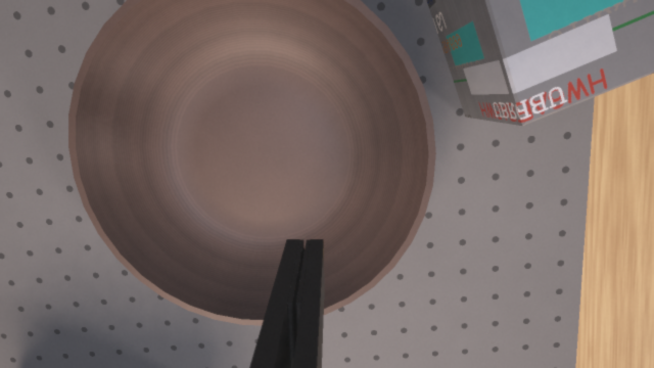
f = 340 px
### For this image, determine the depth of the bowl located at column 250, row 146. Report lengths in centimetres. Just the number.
16.9

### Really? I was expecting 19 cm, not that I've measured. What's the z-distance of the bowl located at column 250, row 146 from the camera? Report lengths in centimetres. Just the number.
16.9

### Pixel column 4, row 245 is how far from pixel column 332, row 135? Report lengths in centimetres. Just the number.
19.2

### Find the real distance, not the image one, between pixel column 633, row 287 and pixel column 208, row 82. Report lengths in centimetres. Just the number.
24.5

